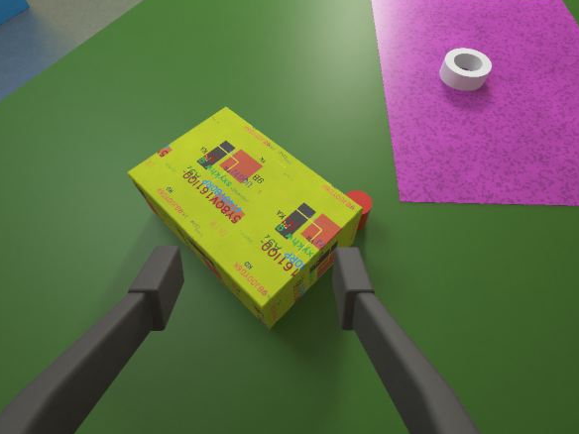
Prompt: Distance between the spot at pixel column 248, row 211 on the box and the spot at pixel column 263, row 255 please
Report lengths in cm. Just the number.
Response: 3.7

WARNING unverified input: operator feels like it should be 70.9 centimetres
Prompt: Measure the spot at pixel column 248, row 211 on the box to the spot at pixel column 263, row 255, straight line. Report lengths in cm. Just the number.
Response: 3.7

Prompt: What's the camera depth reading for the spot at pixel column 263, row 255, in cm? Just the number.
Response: 23.7

